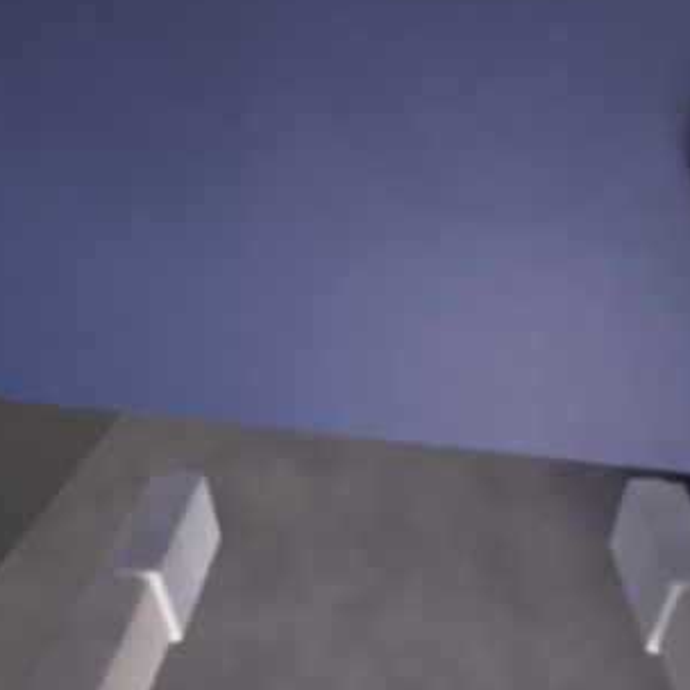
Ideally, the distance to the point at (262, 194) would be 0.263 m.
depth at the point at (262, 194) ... 0.222 m
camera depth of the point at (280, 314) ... 0.248 m
